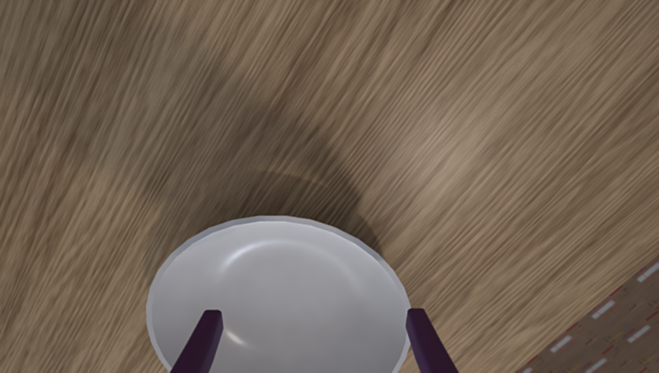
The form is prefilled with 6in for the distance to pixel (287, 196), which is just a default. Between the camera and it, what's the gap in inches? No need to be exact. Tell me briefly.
About 8in.

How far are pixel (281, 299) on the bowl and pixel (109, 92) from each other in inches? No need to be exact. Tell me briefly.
Around 6in.

